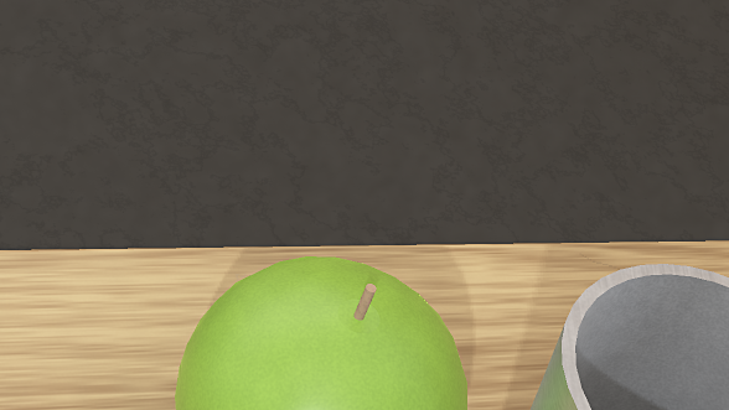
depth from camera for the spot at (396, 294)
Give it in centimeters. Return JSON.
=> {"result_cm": 43.8}
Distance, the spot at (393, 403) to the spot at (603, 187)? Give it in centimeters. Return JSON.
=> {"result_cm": 164.4}
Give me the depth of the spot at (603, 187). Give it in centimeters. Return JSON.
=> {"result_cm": 204.3}
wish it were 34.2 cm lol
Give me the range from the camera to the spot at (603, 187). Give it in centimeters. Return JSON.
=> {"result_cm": 204.3}
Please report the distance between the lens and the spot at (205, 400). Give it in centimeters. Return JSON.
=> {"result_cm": 42.7}
